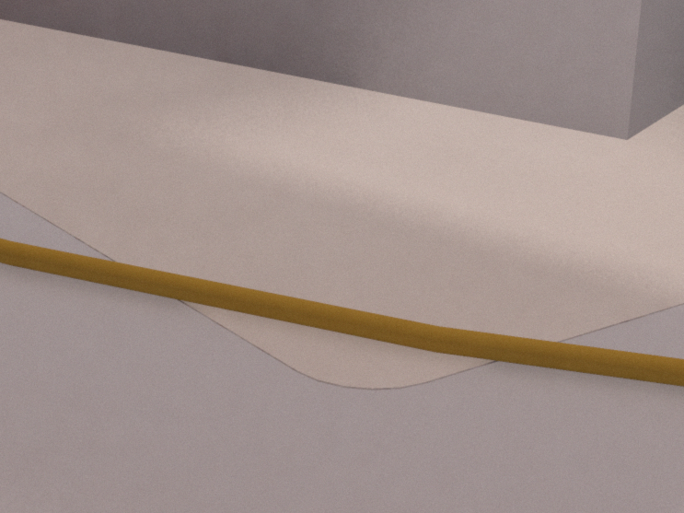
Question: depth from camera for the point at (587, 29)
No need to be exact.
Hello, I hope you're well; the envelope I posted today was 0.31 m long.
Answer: about 0.32 m

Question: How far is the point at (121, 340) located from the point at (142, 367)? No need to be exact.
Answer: about 0.01 m

